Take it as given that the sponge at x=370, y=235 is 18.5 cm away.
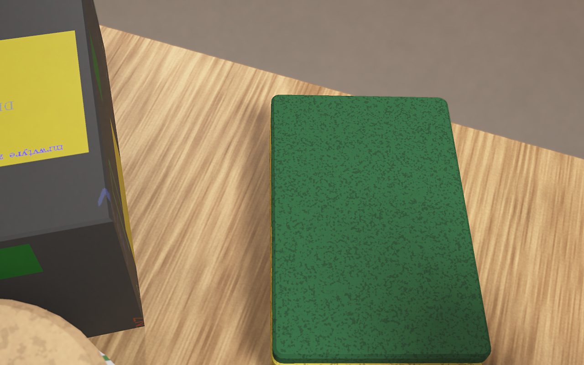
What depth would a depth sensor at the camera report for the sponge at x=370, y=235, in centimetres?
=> 18.5
